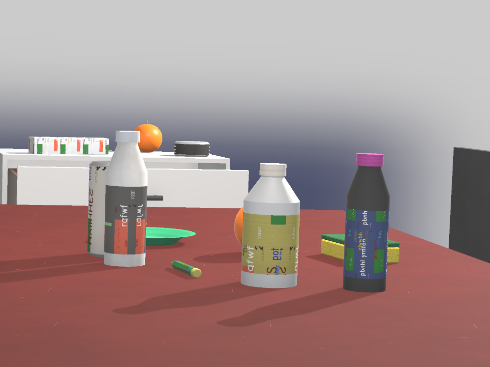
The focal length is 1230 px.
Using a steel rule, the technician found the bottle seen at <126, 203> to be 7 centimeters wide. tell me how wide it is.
Edge to edge, the bottle seen at <126, 203> spans 7 centimeters.

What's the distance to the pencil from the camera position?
Measured from the camera, the pencil is 201 centimeters away.

